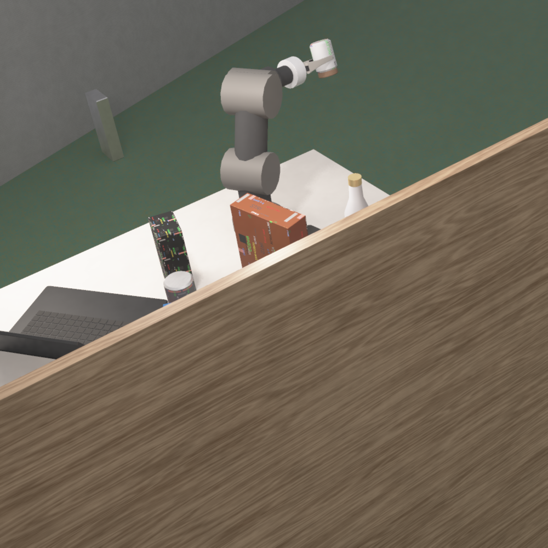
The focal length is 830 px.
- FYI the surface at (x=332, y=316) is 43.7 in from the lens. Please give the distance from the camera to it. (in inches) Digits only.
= 43.7
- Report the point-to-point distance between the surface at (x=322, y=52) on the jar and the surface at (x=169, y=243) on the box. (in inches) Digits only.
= 30.7
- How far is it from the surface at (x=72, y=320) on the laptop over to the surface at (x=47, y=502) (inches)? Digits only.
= 37.4
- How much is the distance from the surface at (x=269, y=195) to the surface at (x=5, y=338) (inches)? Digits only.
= 28.9
